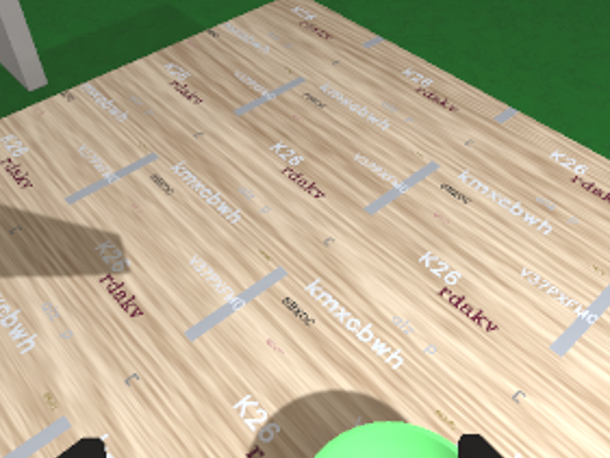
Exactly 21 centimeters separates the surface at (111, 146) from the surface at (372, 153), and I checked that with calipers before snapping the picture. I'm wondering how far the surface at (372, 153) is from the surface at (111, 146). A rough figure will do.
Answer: 21 centimeters
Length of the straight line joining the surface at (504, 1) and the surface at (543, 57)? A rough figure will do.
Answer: 31 centimeters
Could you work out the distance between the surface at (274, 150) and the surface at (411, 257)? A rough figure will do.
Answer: 15 centimeters
